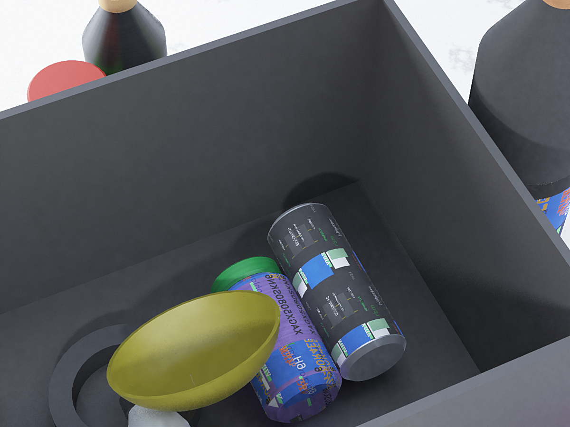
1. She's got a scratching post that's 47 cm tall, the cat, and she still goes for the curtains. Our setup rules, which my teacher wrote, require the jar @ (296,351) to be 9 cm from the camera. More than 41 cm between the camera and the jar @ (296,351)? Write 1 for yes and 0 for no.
1
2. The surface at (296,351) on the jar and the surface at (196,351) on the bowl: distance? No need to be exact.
A string stretched from the surface at (296,351) on the jar to the surface at (196,351) on the bowl would measure 7 cm.
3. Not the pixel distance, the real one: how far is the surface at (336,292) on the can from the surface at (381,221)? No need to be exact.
The direct distance between the surface at (336,292) on the can and the surface at (381,221) works out to 14 cm.
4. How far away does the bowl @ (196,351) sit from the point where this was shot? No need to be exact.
The camera sees the bowl @ (196,351) at a depth of 90 cm.
